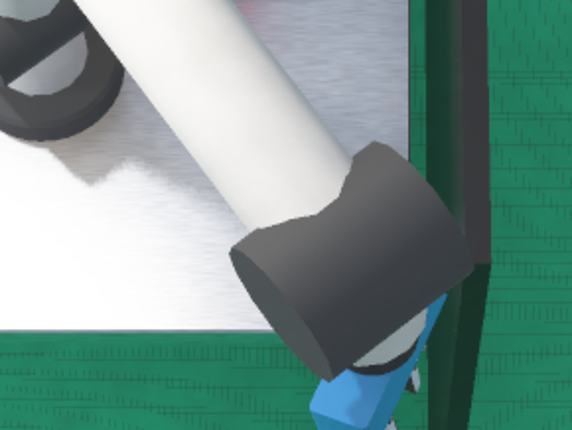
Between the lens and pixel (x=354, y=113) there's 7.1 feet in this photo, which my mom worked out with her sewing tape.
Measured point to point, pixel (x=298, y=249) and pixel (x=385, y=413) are 0.7 feet apart.
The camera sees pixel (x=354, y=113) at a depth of 7.1 feet.
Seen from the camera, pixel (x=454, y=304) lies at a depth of 6.9 feet.
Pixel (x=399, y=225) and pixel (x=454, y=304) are 2 feet apart.
